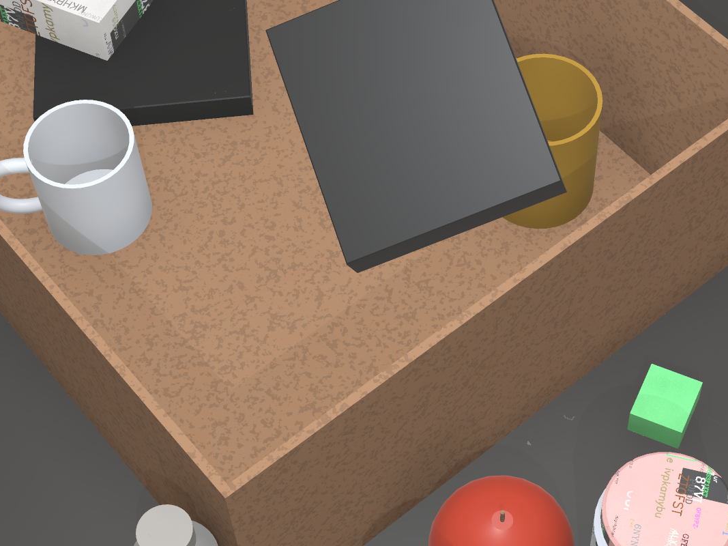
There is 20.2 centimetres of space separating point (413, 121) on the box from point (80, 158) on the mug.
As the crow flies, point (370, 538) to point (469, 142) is 19.7 centimetres.
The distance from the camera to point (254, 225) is 93.3 centimetres.
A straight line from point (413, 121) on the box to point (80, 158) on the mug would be 20.2 centimetres long.
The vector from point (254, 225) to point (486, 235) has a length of 12.5 centimetres.
